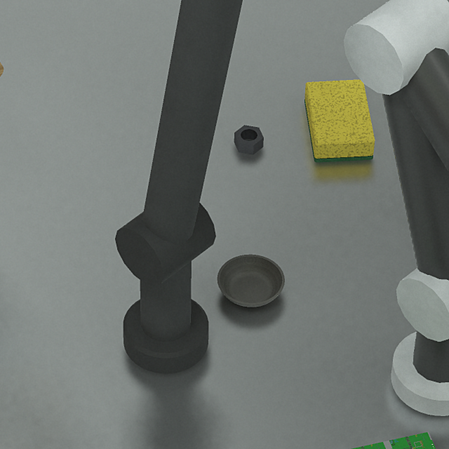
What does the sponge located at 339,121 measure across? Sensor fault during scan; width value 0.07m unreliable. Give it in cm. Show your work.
Depth ≈ 256.5 cm
Edges: (308, 122), (370, 119)
Apparent size = √((370 - 308)² + (122 - 119)²) = 62 px
Focal length ≈ 2090 px
True size = depth · apparent size / focal length = 256.5 · 62 / 2090 = 7.6 cm
